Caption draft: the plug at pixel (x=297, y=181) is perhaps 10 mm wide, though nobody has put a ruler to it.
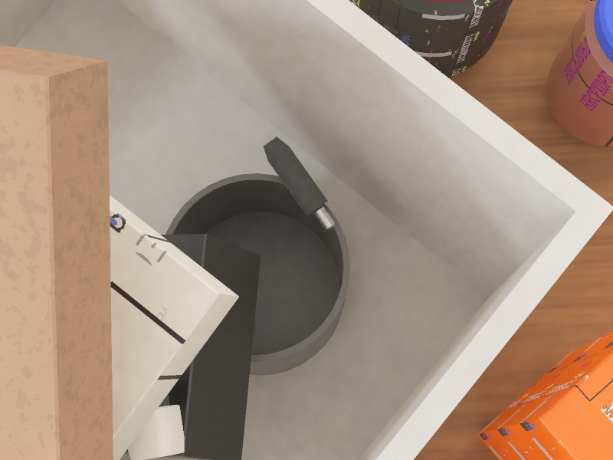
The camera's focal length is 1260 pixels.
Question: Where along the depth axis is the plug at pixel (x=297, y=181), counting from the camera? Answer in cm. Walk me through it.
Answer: Physical size ≈ 1.1 cm
Edge pixels: (290, 191), (310, 177)
Size in pixels = √((310 - 290)² + (191 - 177)²) = 24 px
Depth = focal length · physical size / size in pixels = 1260 · 1.1 / 24 = 57.8 cm
